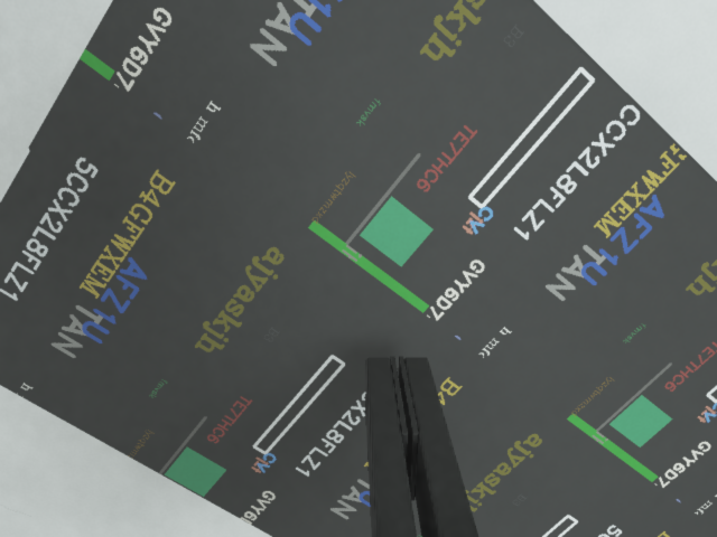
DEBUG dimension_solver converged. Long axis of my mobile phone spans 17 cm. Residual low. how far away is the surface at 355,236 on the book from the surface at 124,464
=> ~11.8 cm.
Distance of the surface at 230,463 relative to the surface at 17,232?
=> ~7.6 cm.
